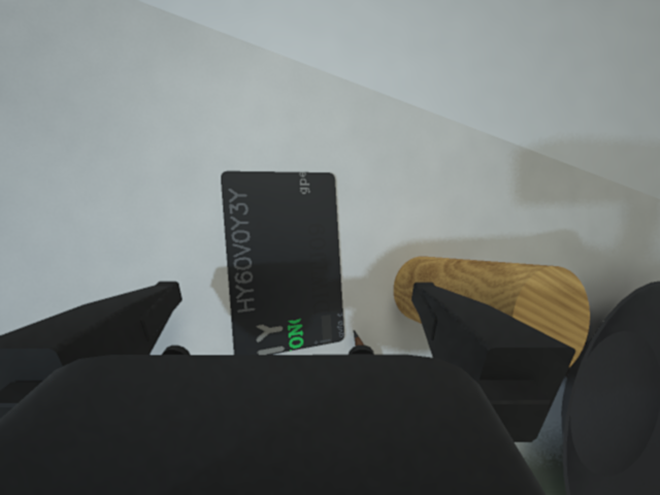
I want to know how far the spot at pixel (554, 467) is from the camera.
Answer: The spot at pixel (554, 467) sits 19.6 centimeters from the camera.
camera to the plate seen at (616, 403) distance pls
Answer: The plate seen at (616, 403) is at a depth of 21 centimeters.
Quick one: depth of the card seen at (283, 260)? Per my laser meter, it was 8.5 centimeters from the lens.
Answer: The z-distance from the camera to the card seen at (283, 260) is 8.5 centimeters.
